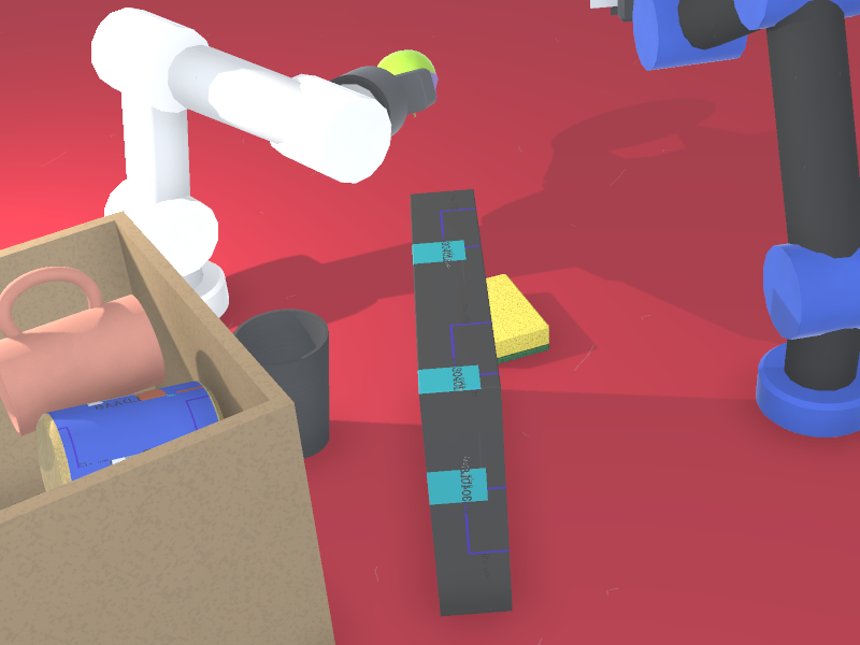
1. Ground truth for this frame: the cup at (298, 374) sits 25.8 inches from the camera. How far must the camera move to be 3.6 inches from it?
22.2 inches
